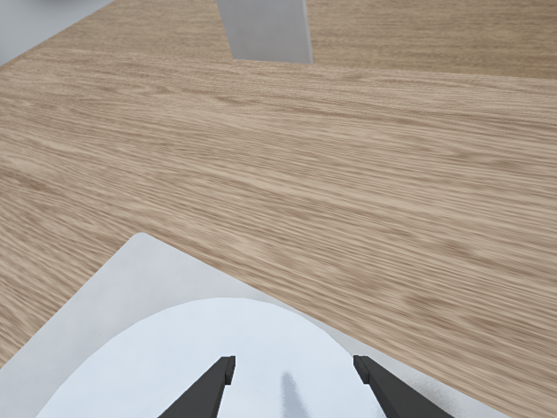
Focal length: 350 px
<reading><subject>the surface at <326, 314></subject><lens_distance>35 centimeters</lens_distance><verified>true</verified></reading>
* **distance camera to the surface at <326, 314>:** 35 centimeters
